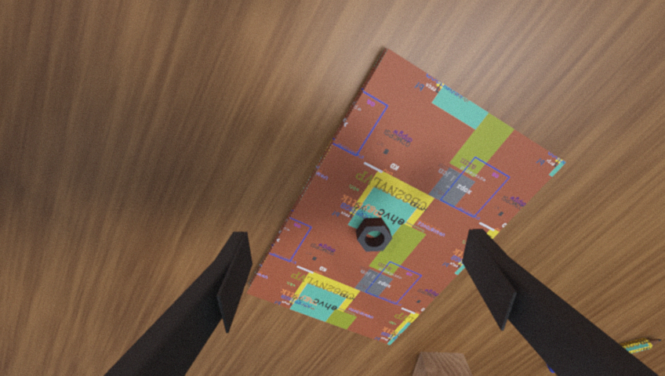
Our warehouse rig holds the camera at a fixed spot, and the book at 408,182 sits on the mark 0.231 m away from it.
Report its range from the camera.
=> 0.231 m, as you mentioned.
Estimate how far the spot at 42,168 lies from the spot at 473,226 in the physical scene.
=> I get 0.339 m.
